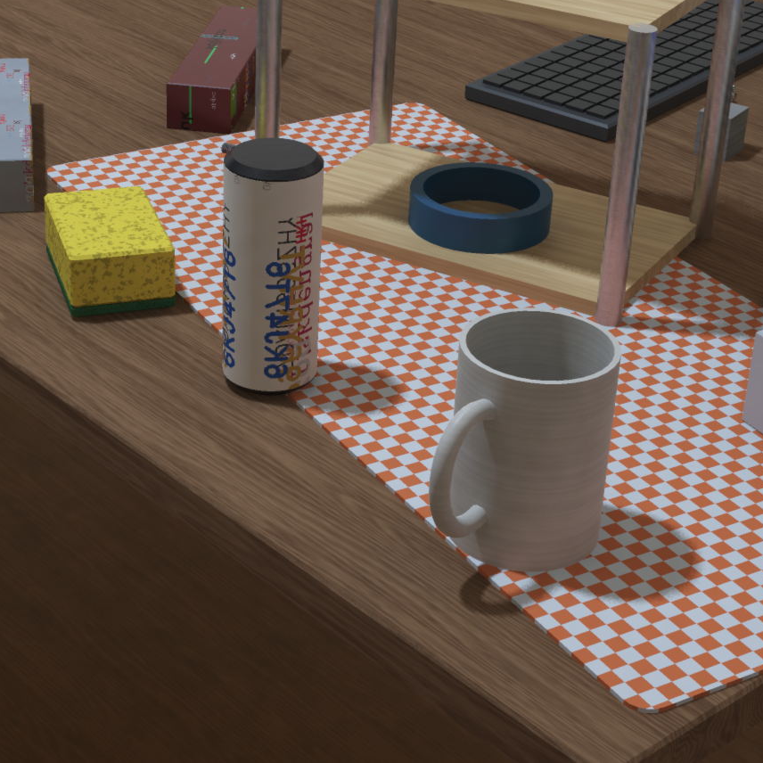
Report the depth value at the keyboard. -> around 1472 mm
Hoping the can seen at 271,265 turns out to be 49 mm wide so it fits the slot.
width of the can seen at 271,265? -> around 52 mm
